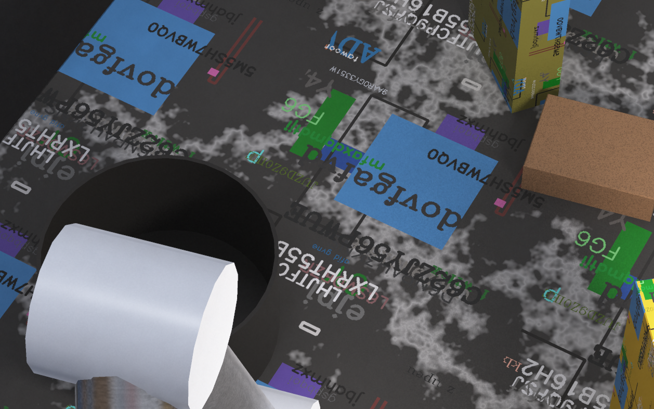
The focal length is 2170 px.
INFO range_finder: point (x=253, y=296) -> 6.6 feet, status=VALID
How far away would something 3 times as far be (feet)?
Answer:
Going by the figure you gave, it's 19.8 feet.
